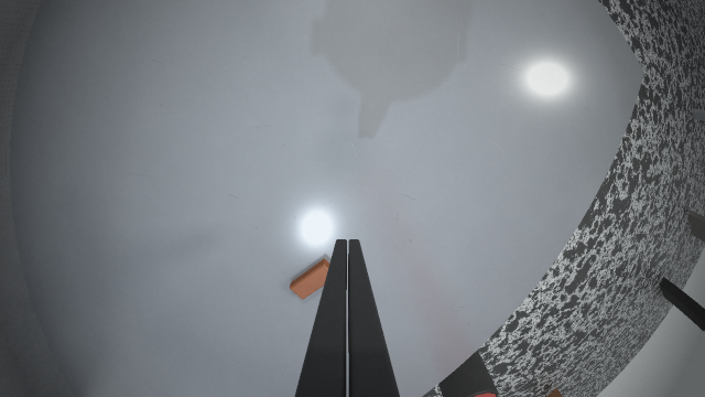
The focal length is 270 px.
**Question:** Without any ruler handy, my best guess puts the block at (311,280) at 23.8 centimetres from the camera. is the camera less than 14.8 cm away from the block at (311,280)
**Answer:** No

